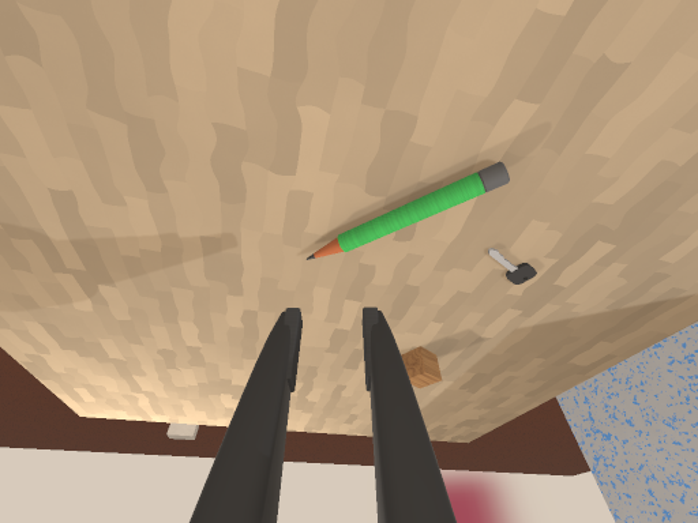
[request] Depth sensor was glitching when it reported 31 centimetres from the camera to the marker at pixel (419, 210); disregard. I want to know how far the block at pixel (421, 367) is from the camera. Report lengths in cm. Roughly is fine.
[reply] 31 centimetres
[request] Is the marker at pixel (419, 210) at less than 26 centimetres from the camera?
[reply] Yes
